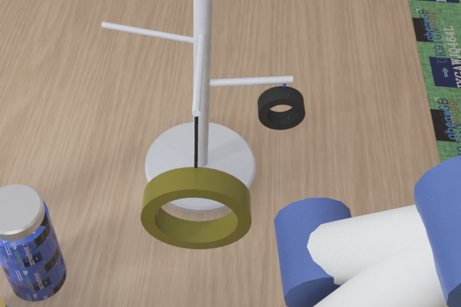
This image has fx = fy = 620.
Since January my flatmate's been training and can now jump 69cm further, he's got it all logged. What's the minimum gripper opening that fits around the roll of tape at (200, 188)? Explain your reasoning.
Depth ≈ 55.4 cm
Endpoints: (142, 208), (251, 208)
Span in pixels = 251 - 142 = 109 px
True span = depth · span in pixels / focal length = 55.4 · 109 / 620 = 9.7 cm
